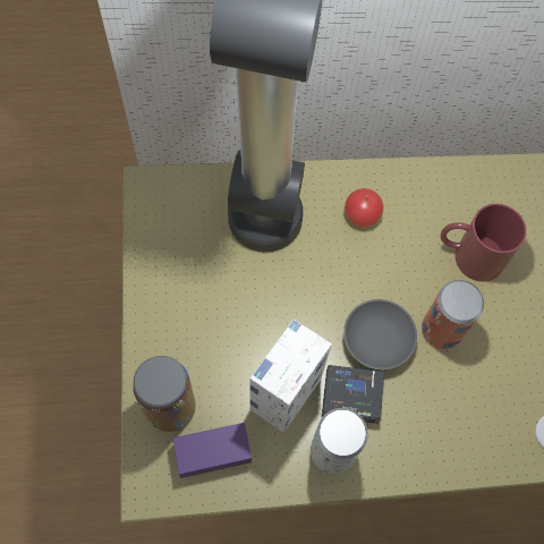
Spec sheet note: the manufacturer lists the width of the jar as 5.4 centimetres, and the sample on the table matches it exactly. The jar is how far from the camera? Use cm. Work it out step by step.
Real size = 5.4 cm (as stated)
Edges: (139, 406), (189, 381)
Size in pixels = √((189 − 139)² + (406 − 381)²) = 56 px
Focal length ≈ 780 px
Depth = focal length × real size ÷ size in pixels = 780 × 5.4 ÷ 56 = 75.2 cm
